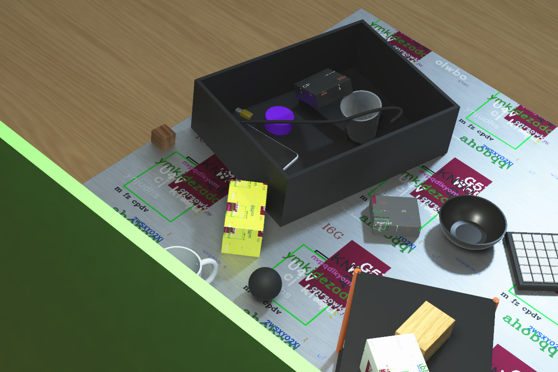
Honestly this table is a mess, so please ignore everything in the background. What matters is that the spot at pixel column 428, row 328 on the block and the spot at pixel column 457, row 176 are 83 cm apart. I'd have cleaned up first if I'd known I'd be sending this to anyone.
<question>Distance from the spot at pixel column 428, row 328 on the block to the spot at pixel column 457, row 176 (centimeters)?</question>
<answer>83</answer>
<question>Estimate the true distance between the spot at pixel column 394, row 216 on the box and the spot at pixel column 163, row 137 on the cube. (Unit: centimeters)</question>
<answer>59</answer>
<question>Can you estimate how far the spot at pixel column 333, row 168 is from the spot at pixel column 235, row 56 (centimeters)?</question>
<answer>241</answer>
